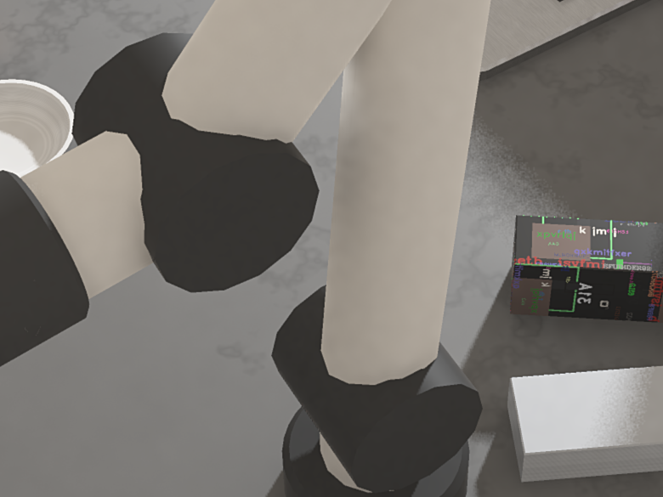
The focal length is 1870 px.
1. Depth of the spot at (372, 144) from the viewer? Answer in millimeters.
797
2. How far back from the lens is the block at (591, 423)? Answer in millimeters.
1011
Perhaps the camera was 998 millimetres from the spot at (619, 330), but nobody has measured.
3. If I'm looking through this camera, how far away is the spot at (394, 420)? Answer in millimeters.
905
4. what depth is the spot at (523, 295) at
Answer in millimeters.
1082
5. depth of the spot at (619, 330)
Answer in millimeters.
1087
